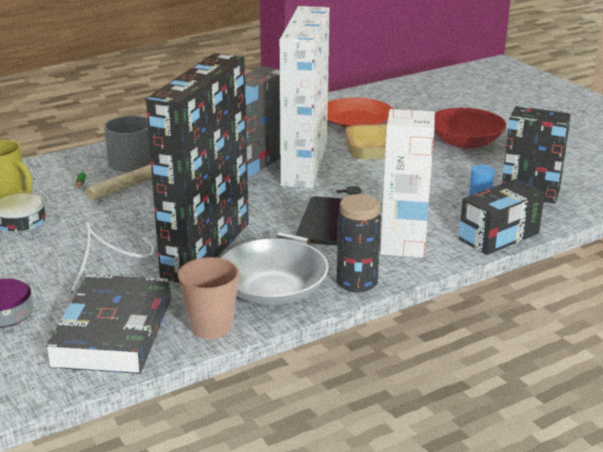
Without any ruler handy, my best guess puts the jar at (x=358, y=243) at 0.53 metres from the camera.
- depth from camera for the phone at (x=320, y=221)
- 1.62 metres
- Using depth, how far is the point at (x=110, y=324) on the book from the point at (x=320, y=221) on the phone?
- 0.45 metres
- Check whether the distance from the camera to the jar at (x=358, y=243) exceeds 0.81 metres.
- yes
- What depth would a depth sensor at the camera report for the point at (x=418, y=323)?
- 2.57 metres
